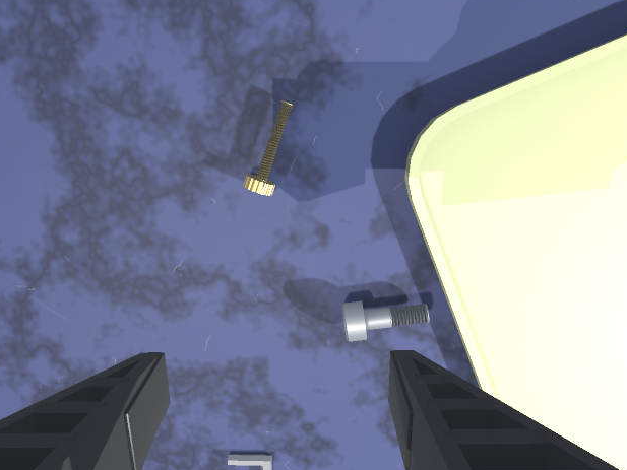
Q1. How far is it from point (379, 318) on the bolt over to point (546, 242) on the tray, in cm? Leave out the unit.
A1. 8.8

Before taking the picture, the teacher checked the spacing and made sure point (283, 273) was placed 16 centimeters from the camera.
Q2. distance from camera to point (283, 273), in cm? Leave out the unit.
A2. 16

